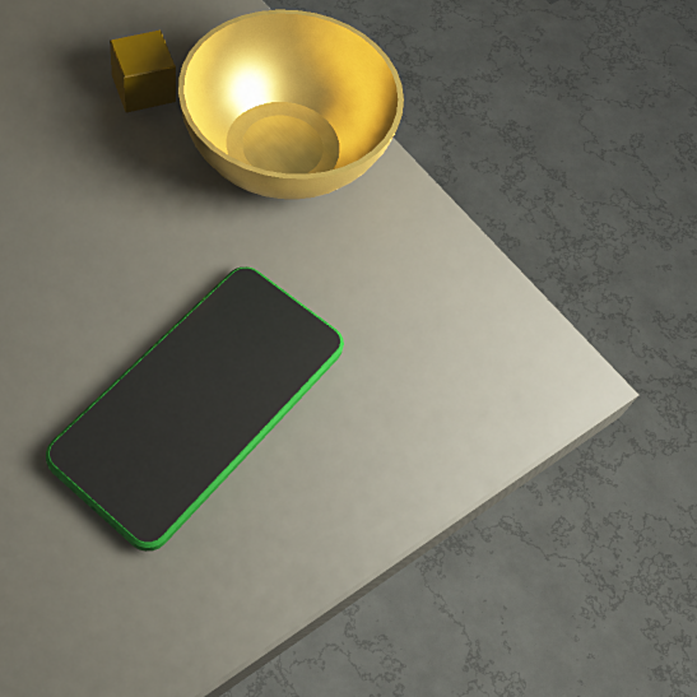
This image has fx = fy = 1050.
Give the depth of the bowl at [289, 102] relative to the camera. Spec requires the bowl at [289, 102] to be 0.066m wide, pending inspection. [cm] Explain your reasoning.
Real size: about 11.8 cm
Endpoints: (180, 104), (403, 104)
Apparent size = 403 - 180 = 223 px
Distance = focal length * real size / apparent size = 1050 * 11.8 / 223 = 55.6 cm
